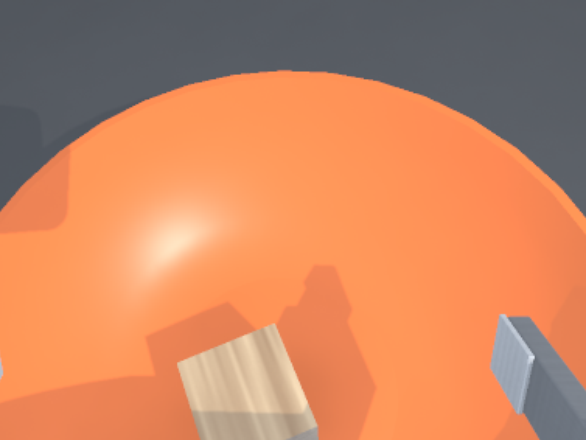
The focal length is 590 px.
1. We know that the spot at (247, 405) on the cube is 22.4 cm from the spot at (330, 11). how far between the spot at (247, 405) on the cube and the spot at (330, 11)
22.4 cm
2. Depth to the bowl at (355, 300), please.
23.6 cm
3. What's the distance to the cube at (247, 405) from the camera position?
18.5 cm
